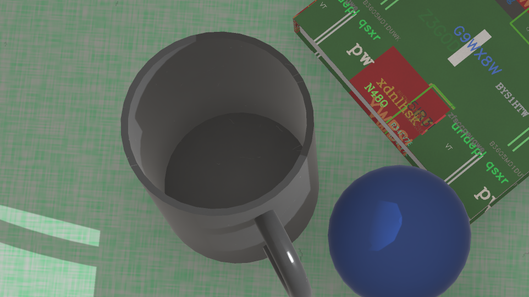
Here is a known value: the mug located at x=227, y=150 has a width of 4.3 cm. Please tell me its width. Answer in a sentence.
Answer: Measured across, the mug located at x=227, y=150 comes to 4.3 cm.
